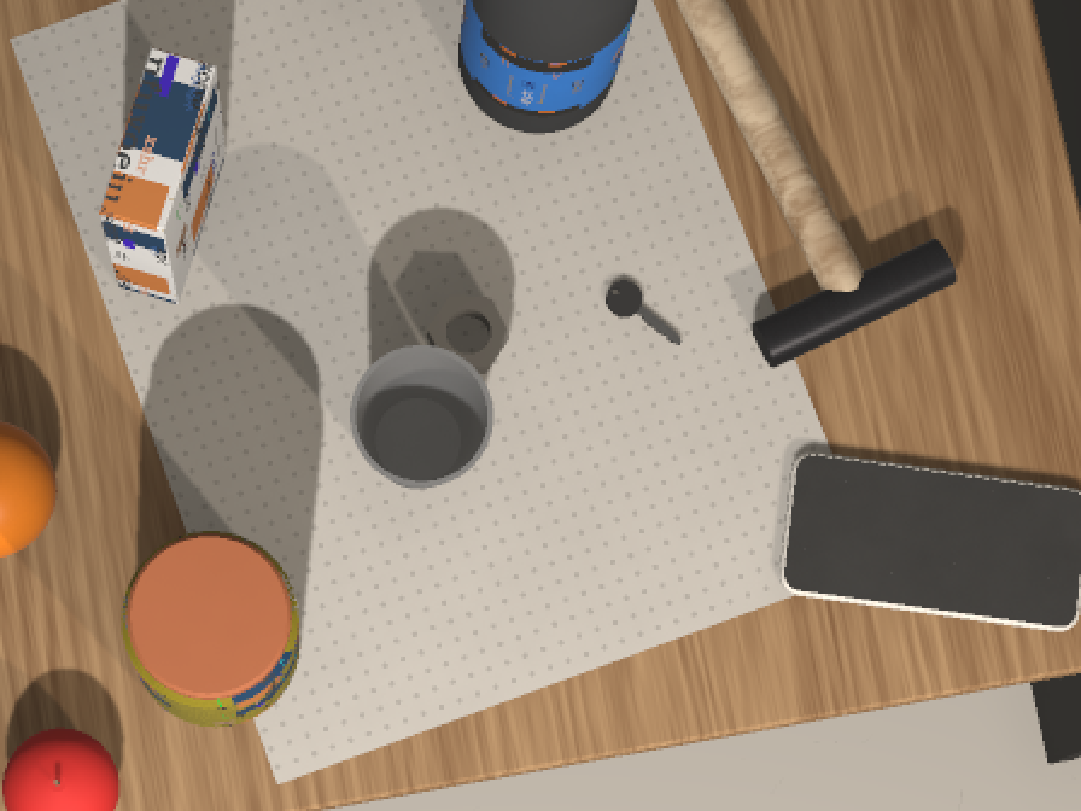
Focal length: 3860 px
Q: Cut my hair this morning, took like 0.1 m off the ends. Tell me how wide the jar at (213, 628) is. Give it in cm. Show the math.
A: Depth ≈ 191.9 cm
Endpoints: (124, 628), (297, 628)
Apparent size = 297 - 124 = 173 px
Physical size = depth × apparent size / focal length = 191.9 × 173 / 3860 = 8.6 cm
